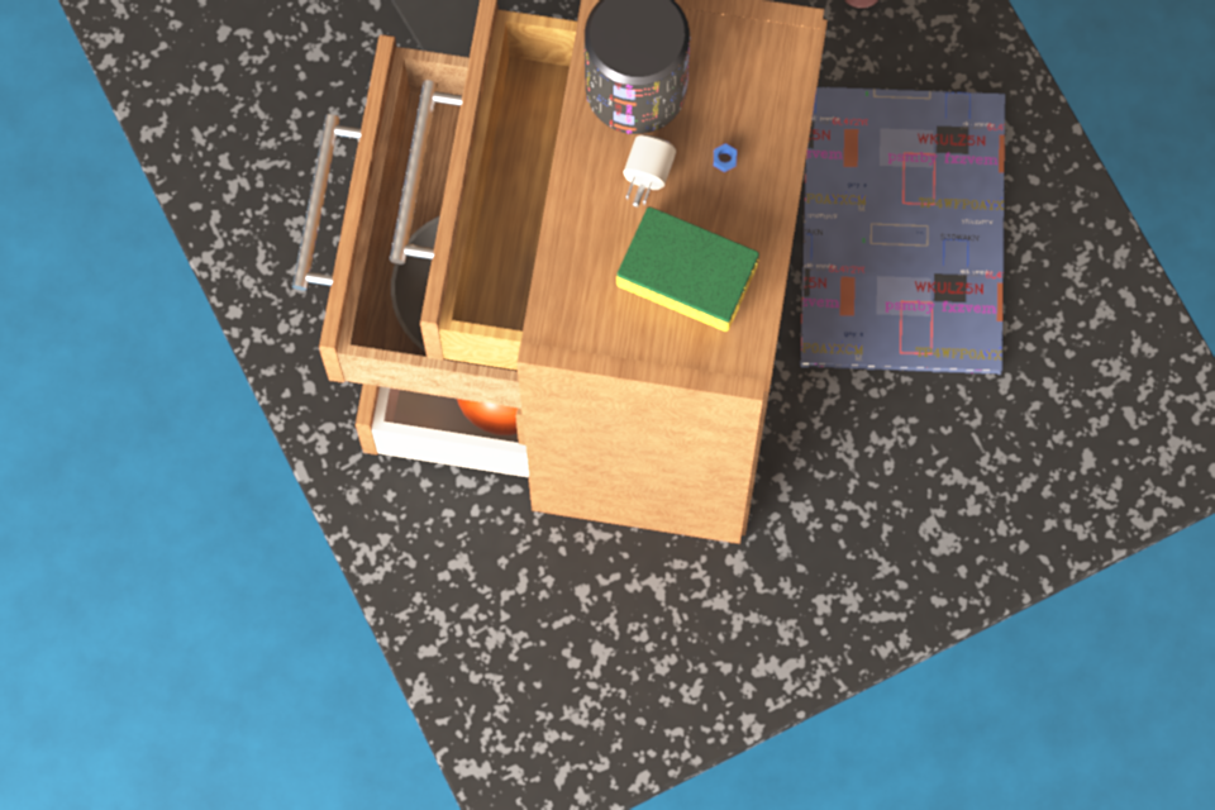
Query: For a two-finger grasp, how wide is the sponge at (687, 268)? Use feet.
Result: approximately 0.2 ft
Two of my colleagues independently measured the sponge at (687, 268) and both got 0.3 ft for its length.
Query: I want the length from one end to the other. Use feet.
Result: 0.3 ft
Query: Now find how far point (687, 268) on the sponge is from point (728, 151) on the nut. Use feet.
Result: approximately 0.3 ft
